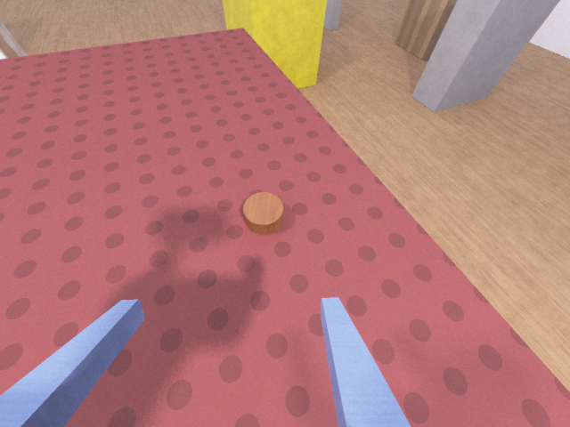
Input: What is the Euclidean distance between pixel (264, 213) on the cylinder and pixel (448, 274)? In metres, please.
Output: The Euclidean distance from pixel (264, 213) on the cylinder to pixel (448, 274) measures 0.191 m.
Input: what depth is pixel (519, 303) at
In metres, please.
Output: The distance from the camera to pixel (519, 303) is 0.83 m.
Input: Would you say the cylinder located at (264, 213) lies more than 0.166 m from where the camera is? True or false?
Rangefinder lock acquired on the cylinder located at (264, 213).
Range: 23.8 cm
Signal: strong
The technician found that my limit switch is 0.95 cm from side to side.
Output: true
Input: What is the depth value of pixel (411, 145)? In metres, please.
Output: Measured from the camera, pixel (411, 145) is 1.314 m away.
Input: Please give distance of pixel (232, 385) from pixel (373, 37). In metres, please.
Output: From pixel (232, 385) to pixel (373, 37) it is 2.829 m.
